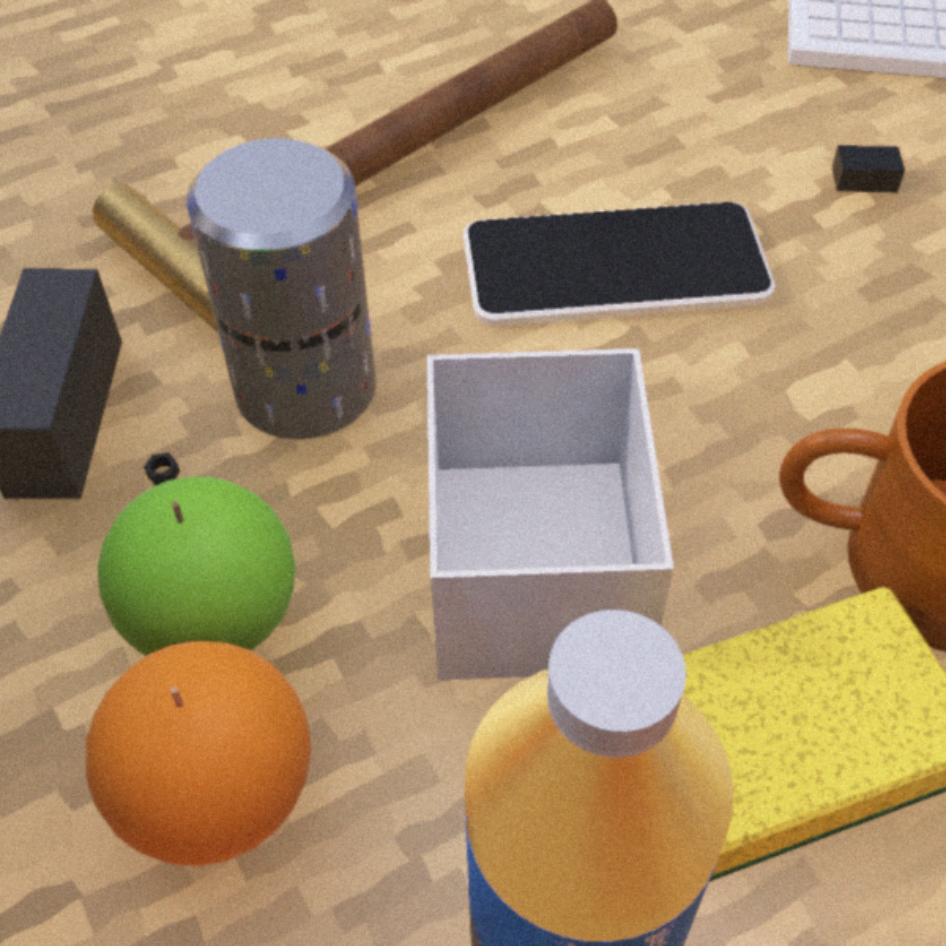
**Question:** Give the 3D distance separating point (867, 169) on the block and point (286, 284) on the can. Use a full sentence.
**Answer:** Point (867, 169) on the block and point (286, 284) on the can are 13.4 inches apart.

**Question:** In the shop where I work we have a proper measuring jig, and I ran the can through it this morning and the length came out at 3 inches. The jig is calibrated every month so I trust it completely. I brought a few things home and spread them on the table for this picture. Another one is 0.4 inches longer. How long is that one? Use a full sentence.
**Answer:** Going by the figure you gave, it's 3.4 inches.

